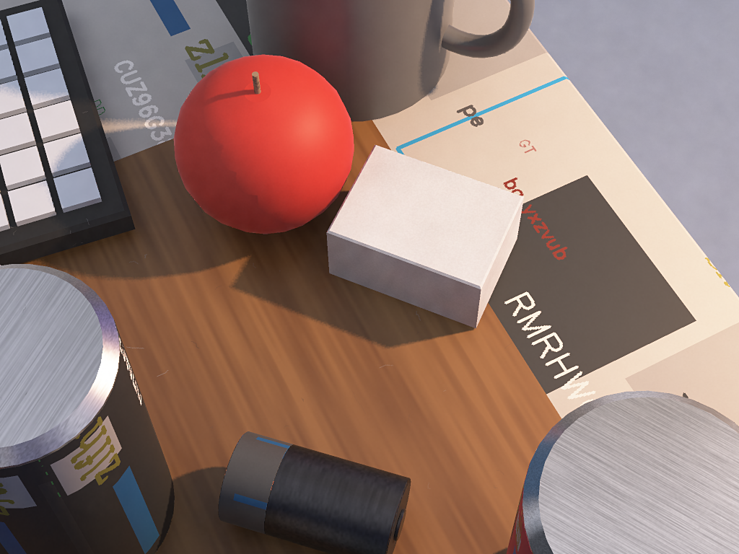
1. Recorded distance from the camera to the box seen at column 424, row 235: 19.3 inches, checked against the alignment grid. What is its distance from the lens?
19.3 inches
